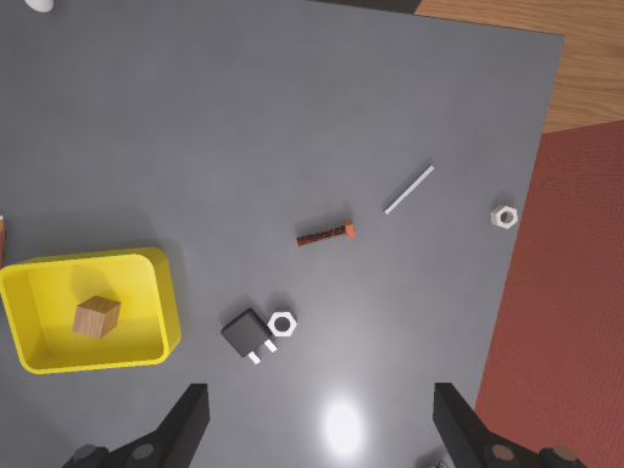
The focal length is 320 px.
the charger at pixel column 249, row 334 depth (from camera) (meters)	0.32
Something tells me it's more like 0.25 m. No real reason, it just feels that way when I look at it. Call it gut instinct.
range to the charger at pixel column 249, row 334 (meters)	0.32
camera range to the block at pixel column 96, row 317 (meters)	0.3
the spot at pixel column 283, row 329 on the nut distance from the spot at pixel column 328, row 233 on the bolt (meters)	0.11
